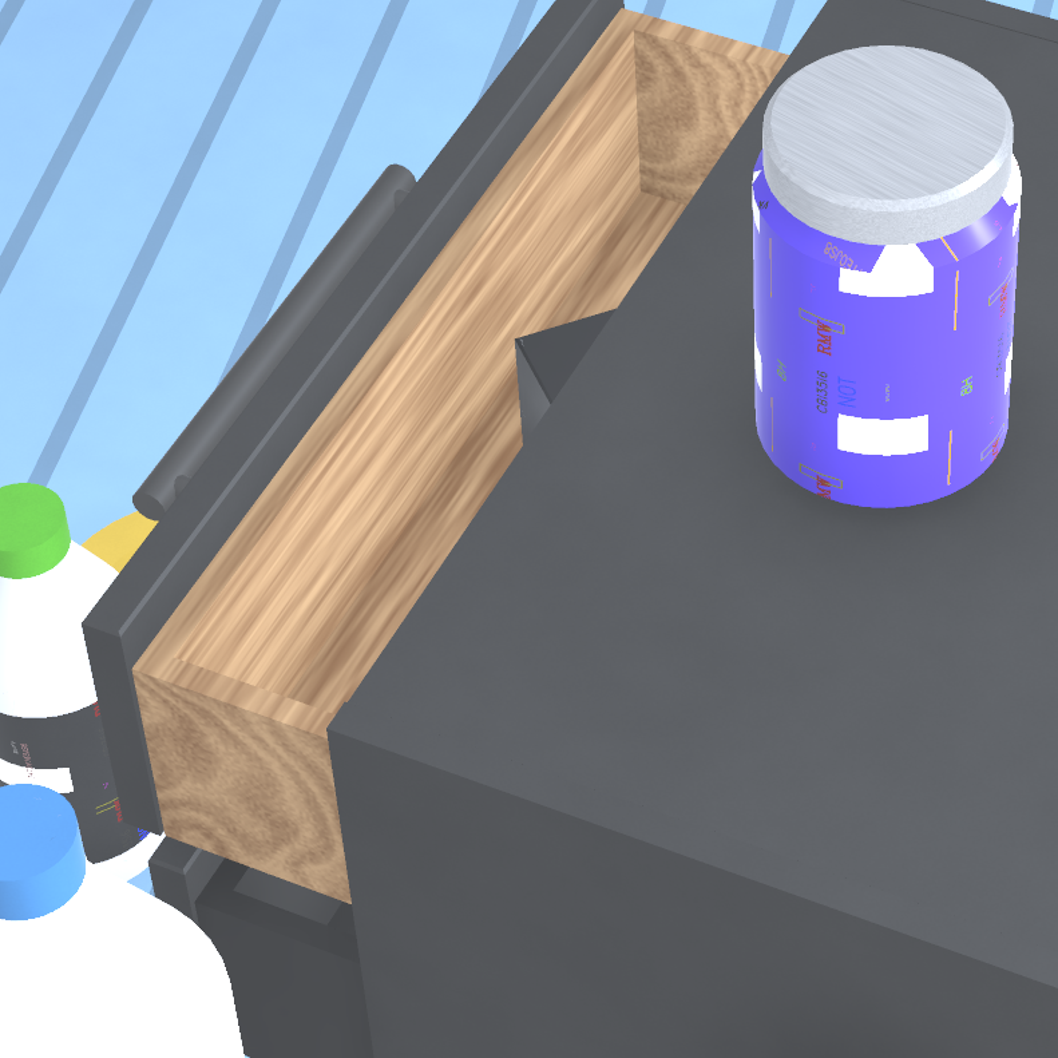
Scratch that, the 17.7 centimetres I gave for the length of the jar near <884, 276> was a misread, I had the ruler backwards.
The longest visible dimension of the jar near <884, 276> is 12.1 centimetres.
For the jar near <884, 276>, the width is 6.6 centimetres.
